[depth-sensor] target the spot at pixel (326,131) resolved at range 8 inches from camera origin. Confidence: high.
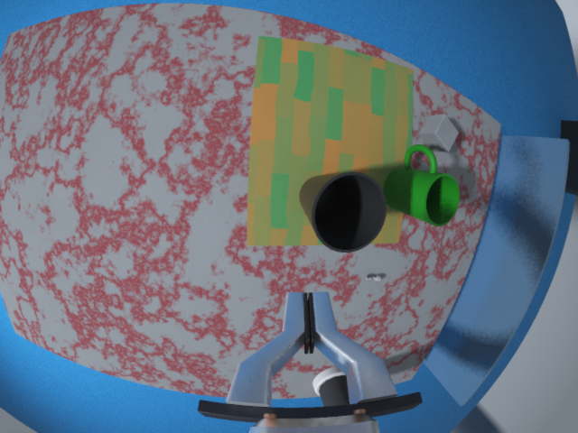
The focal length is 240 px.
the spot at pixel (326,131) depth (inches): 8
